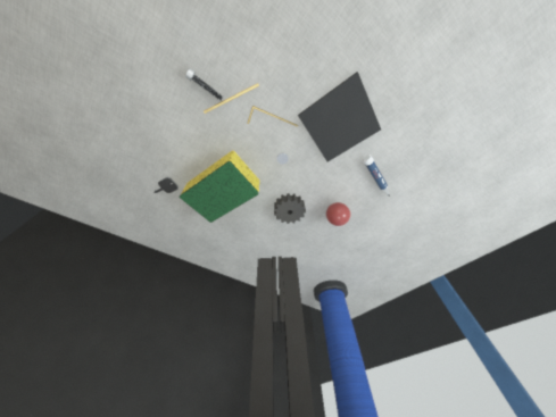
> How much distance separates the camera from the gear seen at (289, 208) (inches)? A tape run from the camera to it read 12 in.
12 in
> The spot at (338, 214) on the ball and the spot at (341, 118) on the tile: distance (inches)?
4.8 in
